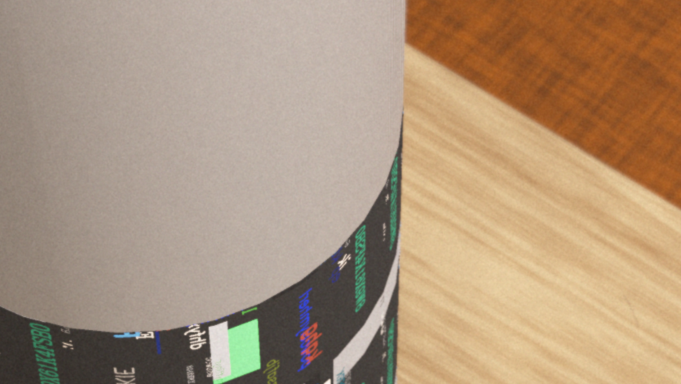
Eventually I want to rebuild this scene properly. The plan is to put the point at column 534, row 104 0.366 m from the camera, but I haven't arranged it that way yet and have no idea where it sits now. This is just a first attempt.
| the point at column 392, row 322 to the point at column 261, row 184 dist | 0.093 m |
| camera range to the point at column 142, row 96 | 0.374 m |
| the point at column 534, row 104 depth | 1.385 m |
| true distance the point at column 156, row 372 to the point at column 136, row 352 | 0.007 m |
